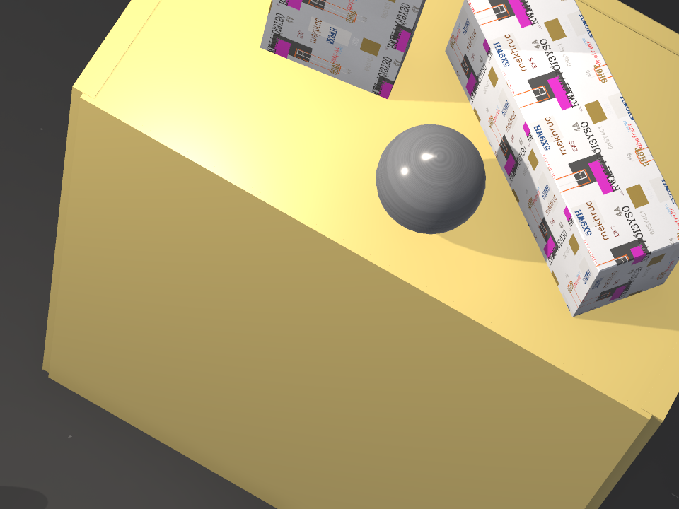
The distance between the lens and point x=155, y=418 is 2.11 meters.
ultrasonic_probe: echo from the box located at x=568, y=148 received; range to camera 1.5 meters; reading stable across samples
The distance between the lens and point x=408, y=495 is 1.8 meters.
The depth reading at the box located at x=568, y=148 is 1.5 meters.
